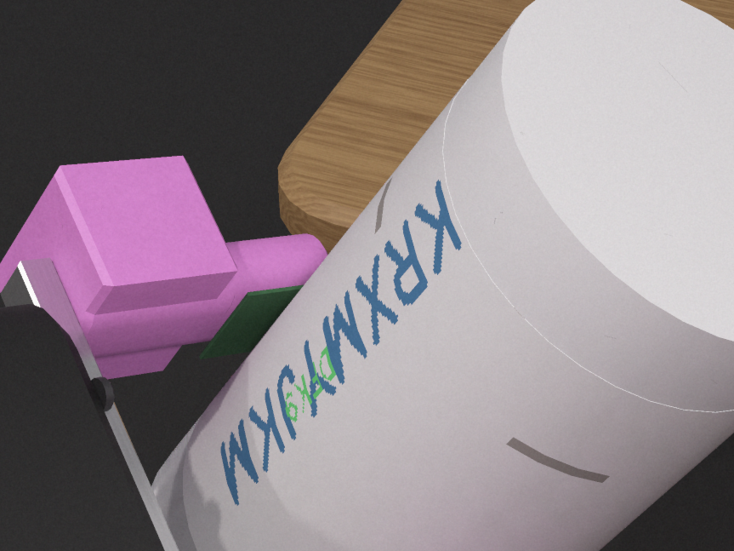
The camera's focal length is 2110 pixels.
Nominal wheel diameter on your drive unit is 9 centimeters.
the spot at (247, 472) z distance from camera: 31.3 centimeters
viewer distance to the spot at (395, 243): 28.2 centimeters
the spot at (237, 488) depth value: 31.5 centimeters
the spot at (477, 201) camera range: 26.6 centimeters
